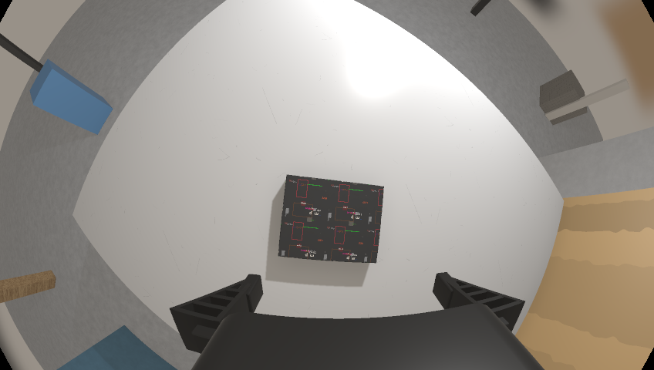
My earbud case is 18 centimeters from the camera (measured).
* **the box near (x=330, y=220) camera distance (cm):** 31.5
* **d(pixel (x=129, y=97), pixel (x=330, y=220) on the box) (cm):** 181
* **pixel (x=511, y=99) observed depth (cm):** 158.3
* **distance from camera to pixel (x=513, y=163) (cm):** 41.1
